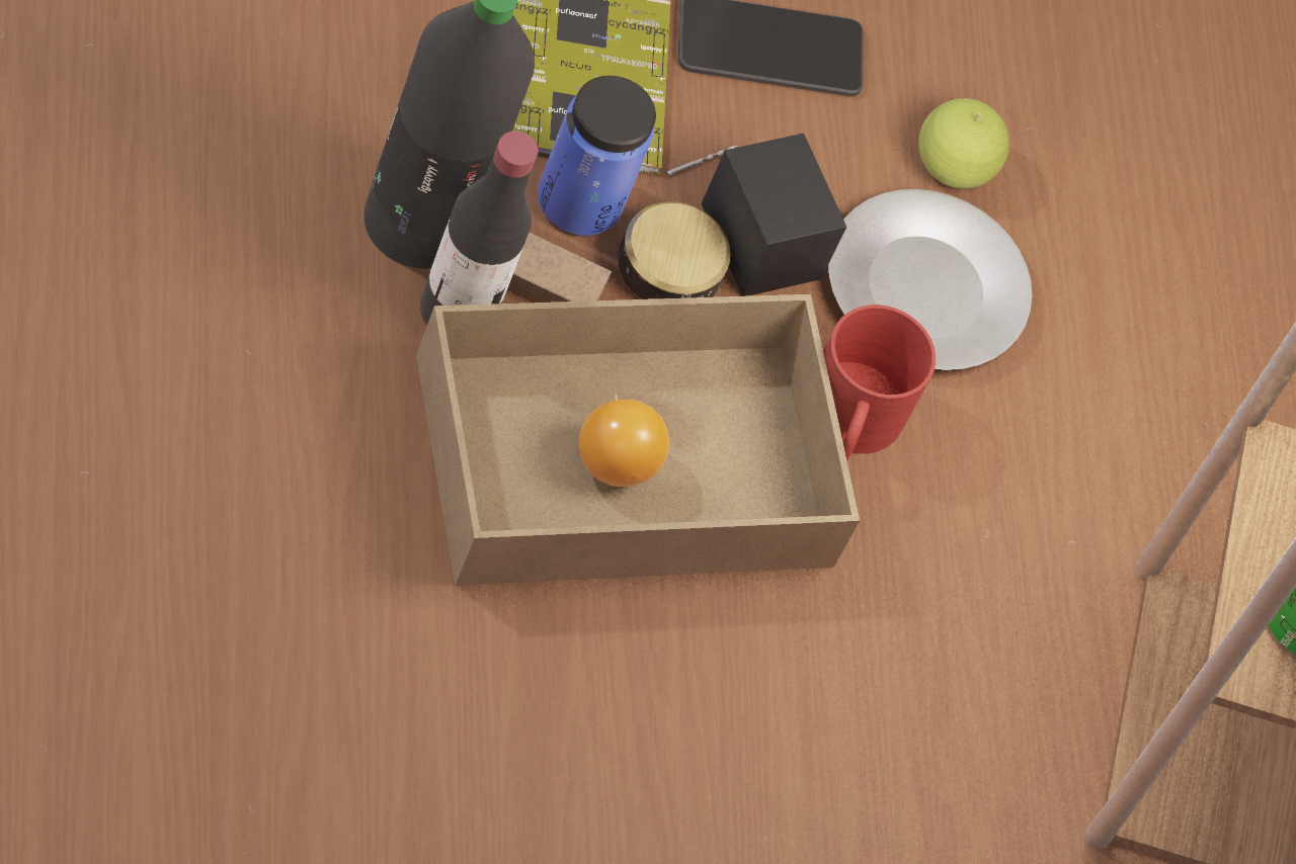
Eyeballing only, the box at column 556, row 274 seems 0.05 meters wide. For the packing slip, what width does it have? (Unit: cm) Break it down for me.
Distance from the camera: about 374.9 cm
Edges: (546, 302), (570, 252)
Size in pixels = sqrt((570 - 546)^2 + (302 - 252)^2) = 55 px
Focal length: about 4820 px
Actual size = distance from the camera * size in pixels / focal length = 374.9 * 55 / 4820 = 4.3 cm
